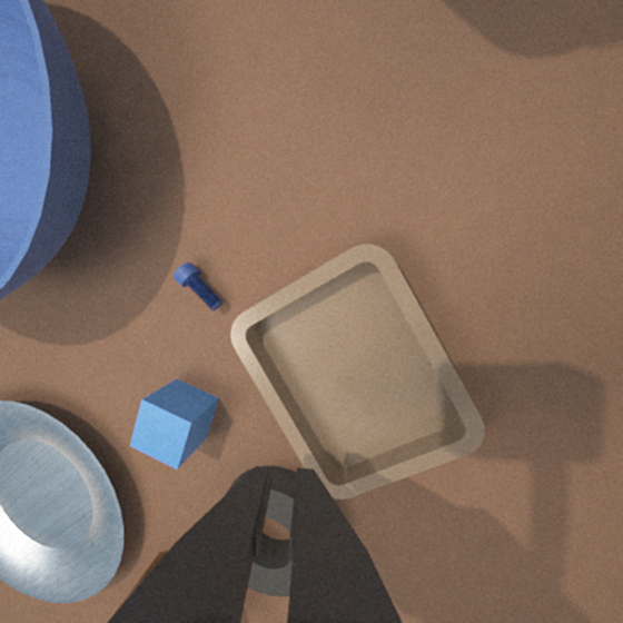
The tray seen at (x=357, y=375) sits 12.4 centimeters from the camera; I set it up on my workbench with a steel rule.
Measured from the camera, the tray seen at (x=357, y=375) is 12.4 centimeters away.
